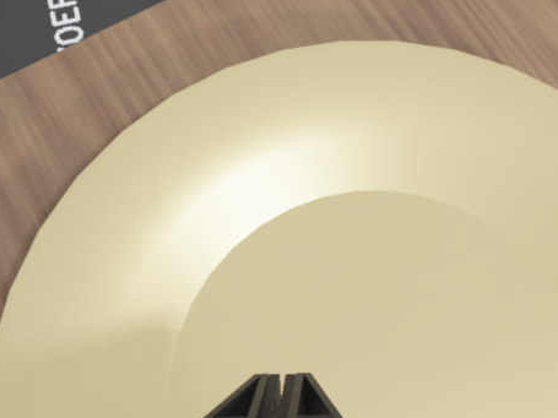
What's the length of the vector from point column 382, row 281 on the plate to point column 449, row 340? 3.2 cm
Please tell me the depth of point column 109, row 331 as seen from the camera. 26.9 cm
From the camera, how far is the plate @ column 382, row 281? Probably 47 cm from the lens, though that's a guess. 28 cm
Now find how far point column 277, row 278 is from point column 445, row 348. 6.4 cm
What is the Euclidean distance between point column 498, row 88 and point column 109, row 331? 16.4 cm
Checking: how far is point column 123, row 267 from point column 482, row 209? 13.2 cm
